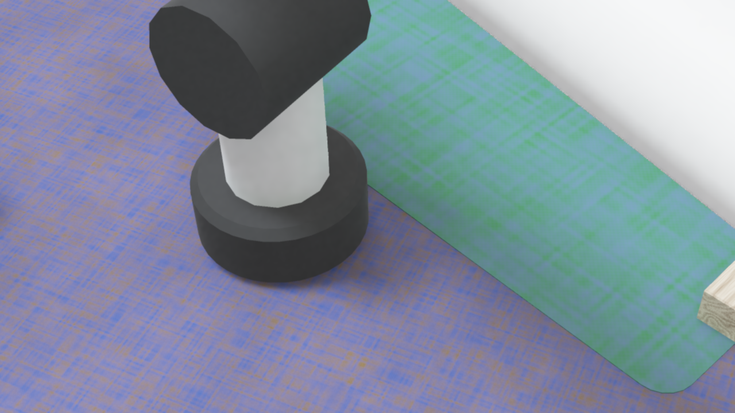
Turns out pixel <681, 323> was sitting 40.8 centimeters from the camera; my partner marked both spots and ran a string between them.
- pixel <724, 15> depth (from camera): 20.7 centimeters
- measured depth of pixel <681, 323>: 40.8 centimeters
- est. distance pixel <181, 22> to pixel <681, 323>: 19.8 centimeters
